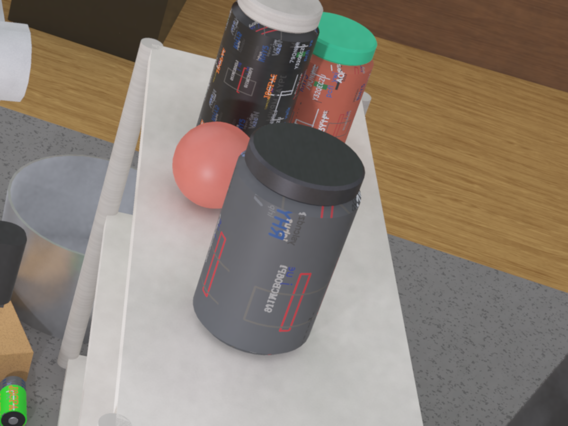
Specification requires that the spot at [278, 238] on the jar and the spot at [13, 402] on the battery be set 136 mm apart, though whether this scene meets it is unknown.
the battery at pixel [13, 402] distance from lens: 1296 mm
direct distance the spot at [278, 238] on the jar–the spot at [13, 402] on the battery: 566 mm
